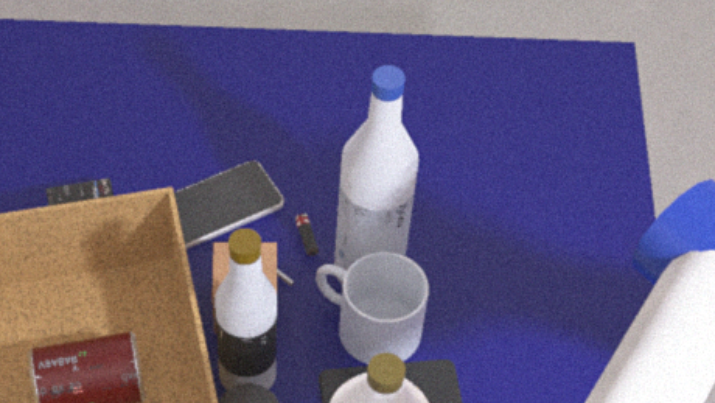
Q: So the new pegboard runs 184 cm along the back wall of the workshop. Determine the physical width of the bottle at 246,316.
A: About 6 cm.
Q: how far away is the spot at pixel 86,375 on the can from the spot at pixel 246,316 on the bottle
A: About 18 cm.
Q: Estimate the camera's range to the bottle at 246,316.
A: About 136 cm.
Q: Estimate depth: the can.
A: About 142 cm.
